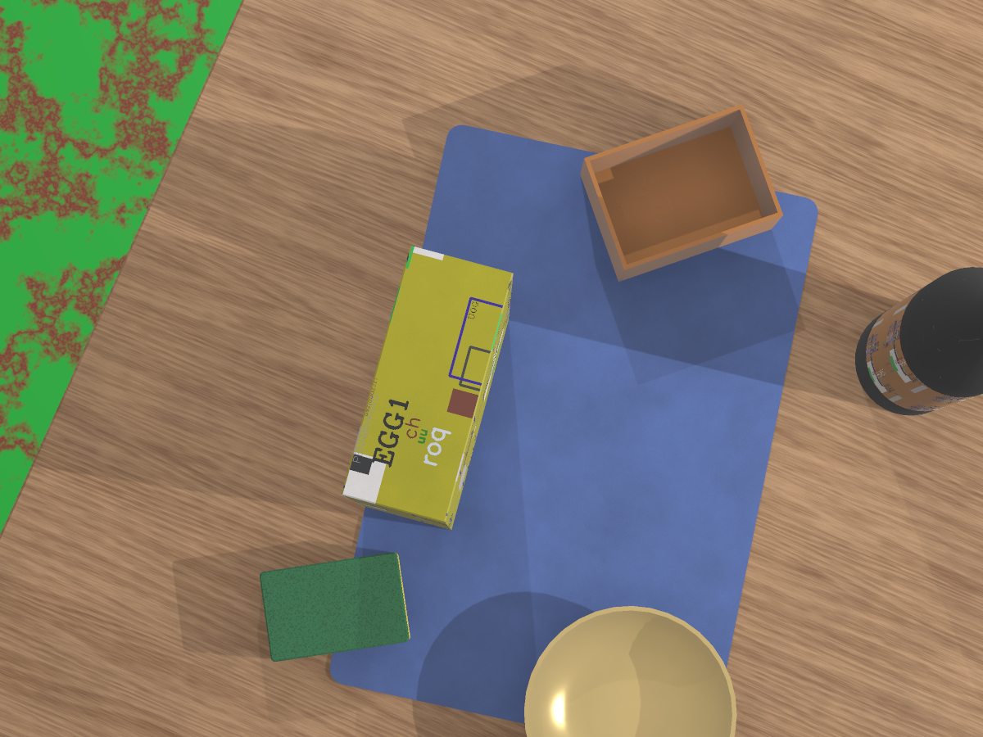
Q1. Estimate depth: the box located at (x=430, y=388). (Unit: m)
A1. Approx. 1.16 m

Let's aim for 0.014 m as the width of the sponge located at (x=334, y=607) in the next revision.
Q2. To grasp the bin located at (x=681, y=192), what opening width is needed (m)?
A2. Approx. 0.119 m

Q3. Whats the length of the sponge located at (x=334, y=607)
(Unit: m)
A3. Approx. 0.094 m

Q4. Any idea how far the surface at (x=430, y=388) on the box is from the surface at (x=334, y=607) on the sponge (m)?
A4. Approx. 0.248 m

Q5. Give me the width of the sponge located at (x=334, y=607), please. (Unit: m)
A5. Approx. 0.061 m

